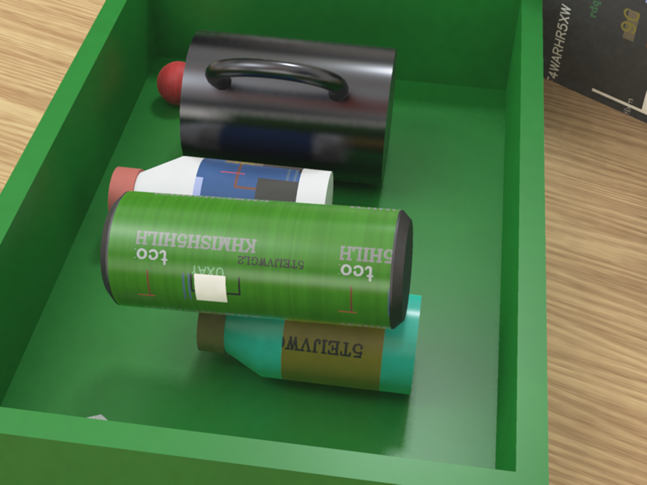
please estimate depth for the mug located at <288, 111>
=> About 0.6 metres.
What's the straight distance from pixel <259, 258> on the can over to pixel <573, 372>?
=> About 0.183 metres.
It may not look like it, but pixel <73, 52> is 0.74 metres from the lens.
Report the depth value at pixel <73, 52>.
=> 0.74 metres.
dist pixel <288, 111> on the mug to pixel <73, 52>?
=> About 0.219 metres.
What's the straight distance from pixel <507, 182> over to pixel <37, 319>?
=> About 0.265 metres.
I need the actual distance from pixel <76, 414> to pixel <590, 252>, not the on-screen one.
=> About 0.288 metres.
